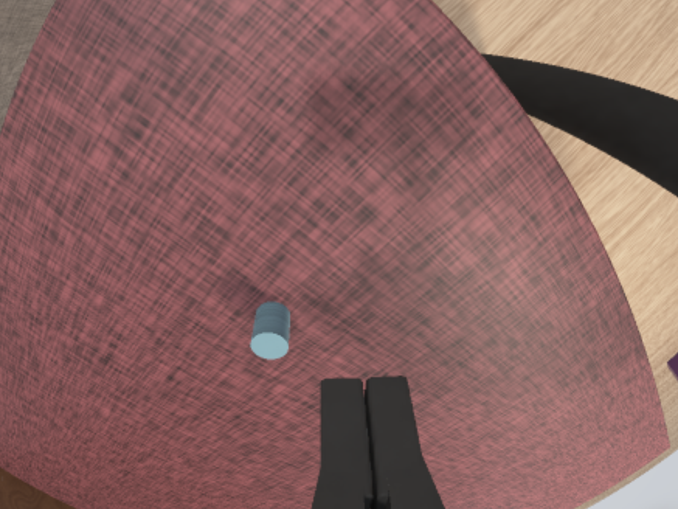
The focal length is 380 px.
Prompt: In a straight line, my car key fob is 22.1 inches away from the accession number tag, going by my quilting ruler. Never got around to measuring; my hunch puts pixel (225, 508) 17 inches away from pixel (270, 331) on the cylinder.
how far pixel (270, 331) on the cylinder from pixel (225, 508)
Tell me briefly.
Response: My estimate is 13.9 inches.

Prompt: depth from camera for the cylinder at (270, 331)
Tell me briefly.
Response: Estimated at 7.5 inches.

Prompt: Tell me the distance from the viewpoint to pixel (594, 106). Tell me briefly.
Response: It's roughly 12.9 inches from the lens.

